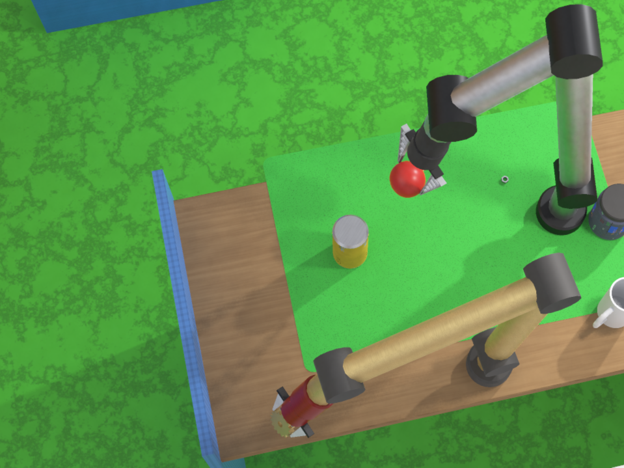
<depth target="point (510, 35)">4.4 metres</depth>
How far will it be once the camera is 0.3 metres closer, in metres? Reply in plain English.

That comes to 4.1 metres.

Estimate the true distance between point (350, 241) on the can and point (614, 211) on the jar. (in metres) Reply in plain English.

It comes to 0.67 metres.

